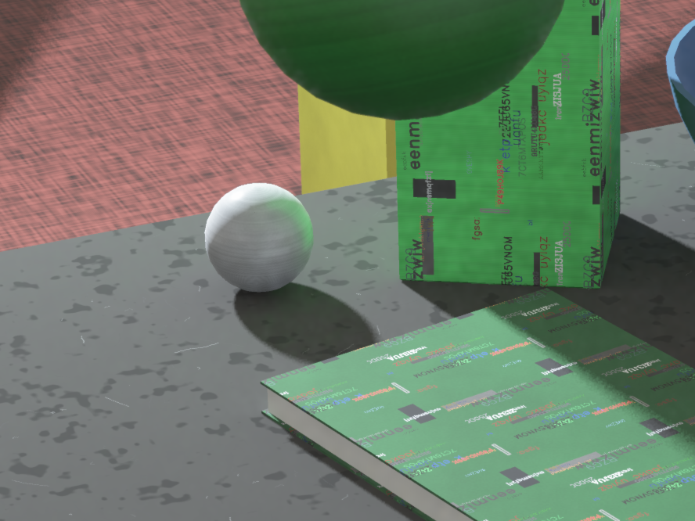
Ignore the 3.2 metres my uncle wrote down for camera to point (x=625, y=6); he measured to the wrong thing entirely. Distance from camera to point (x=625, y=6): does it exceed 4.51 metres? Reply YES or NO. NO
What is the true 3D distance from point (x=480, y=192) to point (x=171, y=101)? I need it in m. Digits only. 2.07
